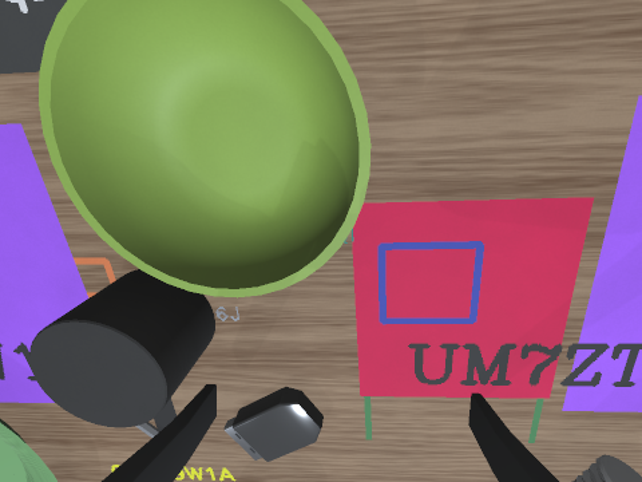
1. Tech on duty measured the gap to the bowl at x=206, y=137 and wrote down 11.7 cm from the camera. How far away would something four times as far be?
That would be 46.8 cm.
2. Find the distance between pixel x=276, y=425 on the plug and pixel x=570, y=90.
Pixel x=276, y=425 on the plug and pixel x=570, y=90 are 17.1 cm apart.
